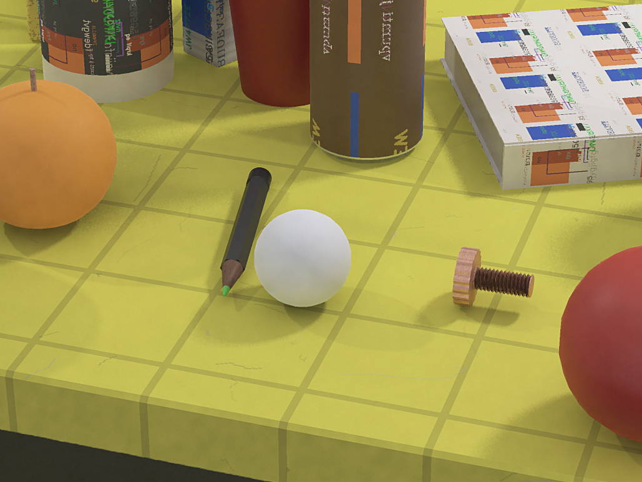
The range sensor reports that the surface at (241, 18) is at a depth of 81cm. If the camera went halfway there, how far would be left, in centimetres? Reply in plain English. That would be 40.5cm.
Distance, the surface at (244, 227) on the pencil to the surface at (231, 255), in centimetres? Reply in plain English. Straight line: 1.9cm.
